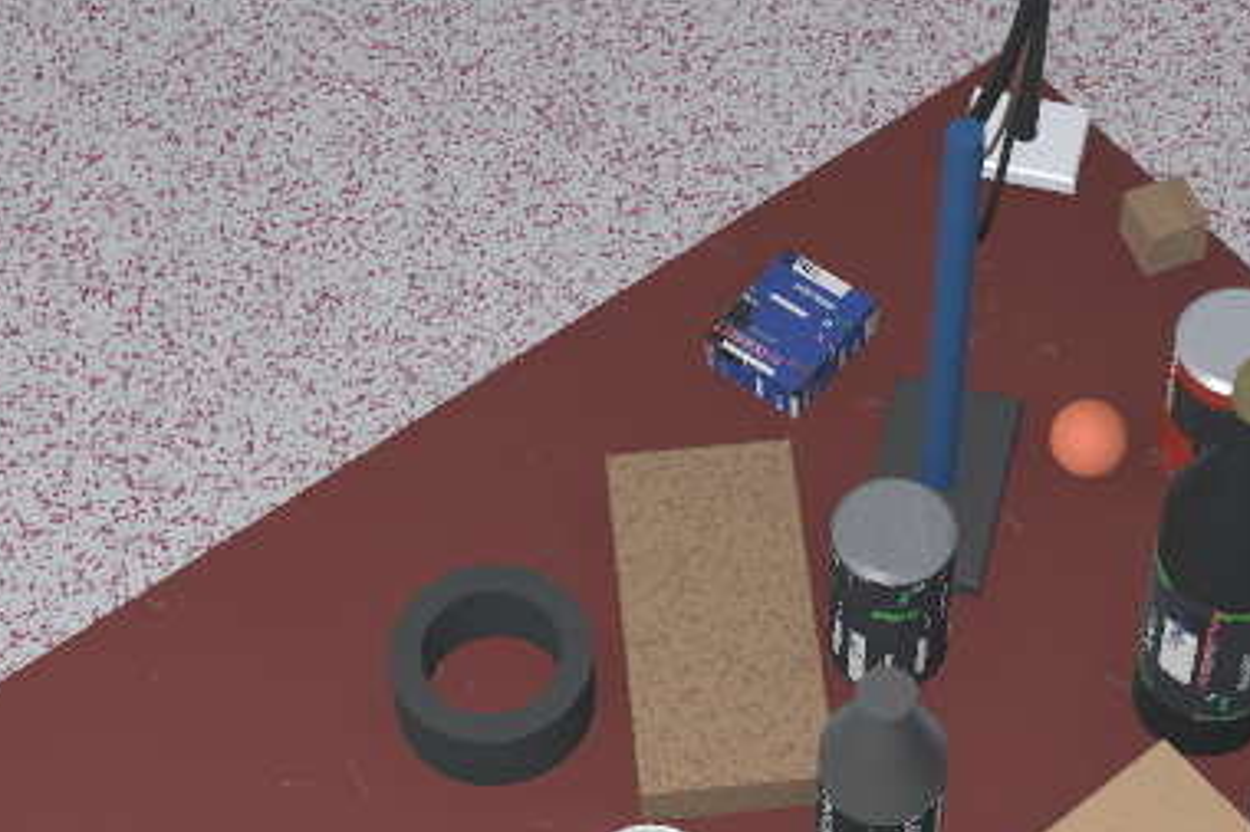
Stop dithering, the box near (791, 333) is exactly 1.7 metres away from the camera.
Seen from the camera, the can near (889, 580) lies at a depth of 1.5 metres.
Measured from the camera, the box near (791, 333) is 1.7 metres away.
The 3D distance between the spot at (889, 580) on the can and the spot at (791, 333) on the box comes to 0.2 metres.
